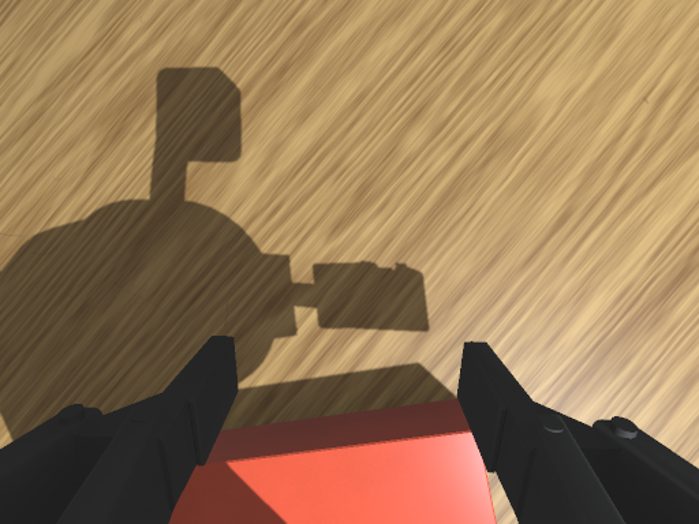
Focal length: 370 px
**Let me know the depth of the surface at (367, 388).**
About 17.9 cm from the camera.

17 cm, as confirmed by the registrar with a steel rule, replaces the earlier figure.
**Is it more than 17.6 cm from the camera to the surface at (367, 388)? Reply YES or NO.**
NO

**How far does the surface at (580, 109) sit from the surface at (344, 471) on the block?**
Straight line: 18.6 cm.

